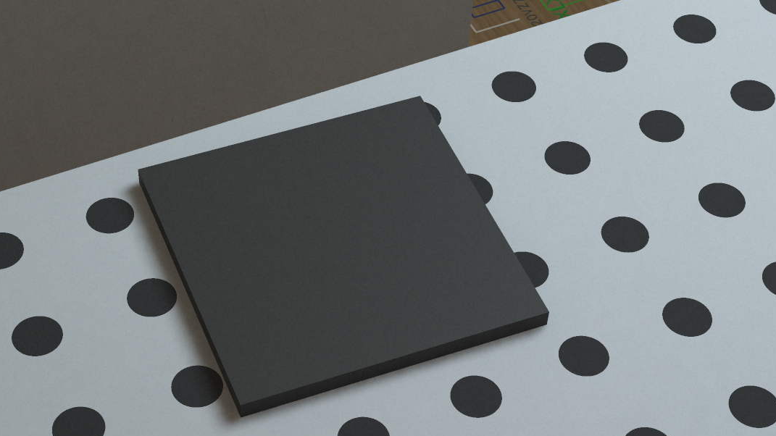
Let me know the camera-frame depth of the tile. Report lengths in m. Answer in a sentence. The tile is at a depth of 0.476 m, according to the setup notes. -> The stated value is 0.476 m.
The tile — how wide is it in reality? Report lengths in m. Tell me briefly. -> 0.088 m wide.
